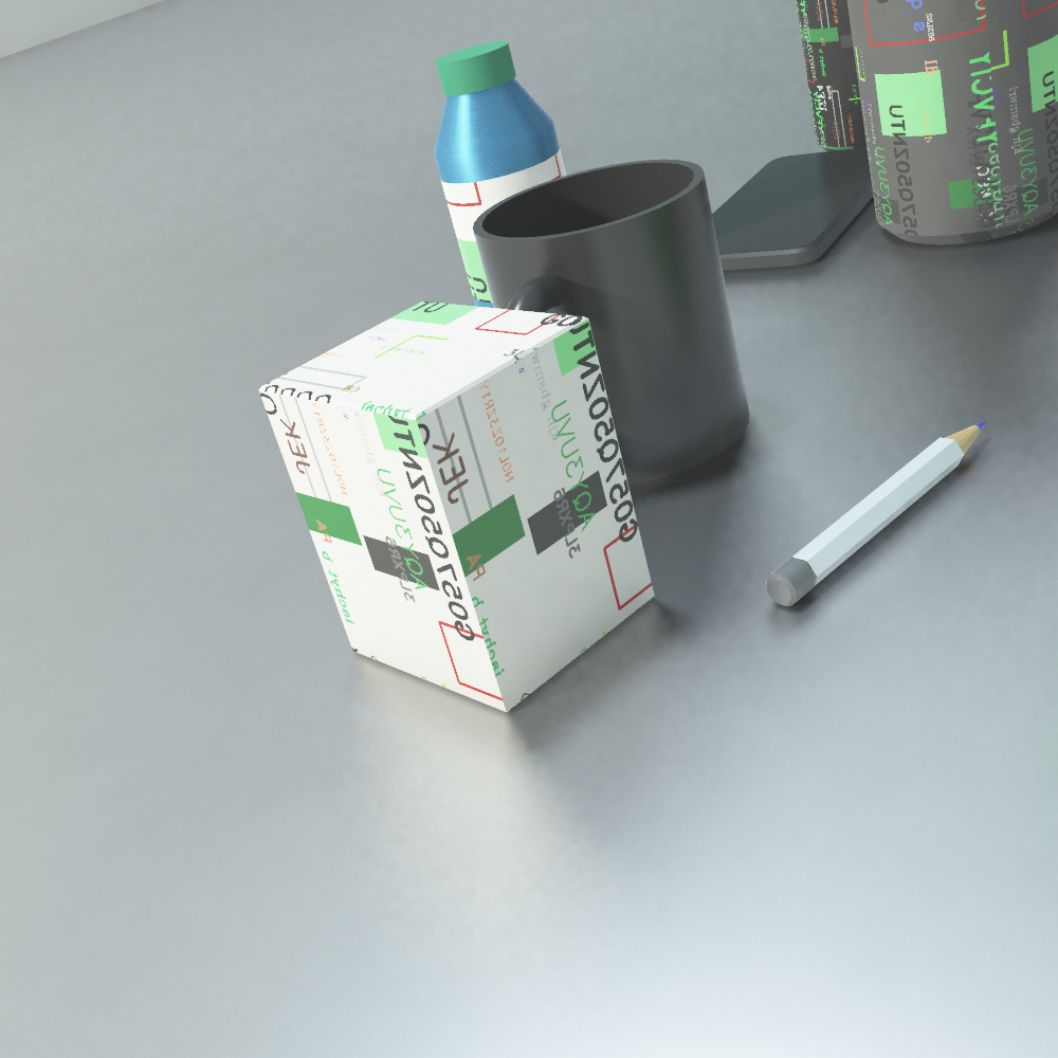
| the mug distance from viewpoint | 40.5 centimeters |
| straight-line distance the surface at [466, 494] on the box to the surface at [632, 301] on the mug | 11.5 centimeters |
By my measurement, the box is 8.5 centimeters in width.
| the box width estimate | 8.5 centimeters |
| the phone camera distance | 61.7 centimeters |
